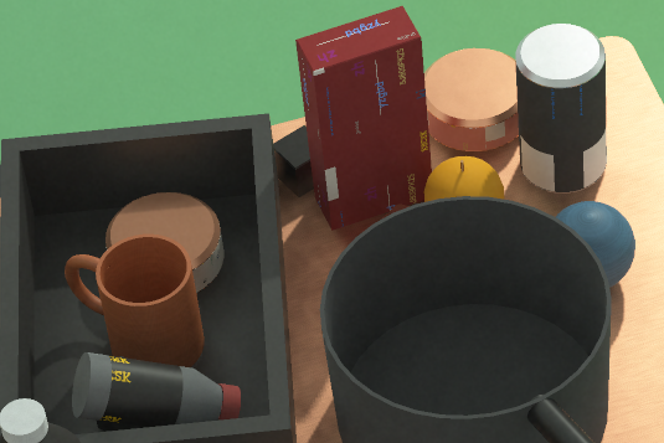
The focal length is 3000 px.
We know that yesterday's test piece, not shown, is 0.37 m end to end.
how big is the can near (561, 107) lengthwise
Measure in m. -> 0.13 m end to end.
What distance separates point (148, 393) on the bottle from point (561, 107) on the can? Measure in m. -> My estimate is 0.38 m.
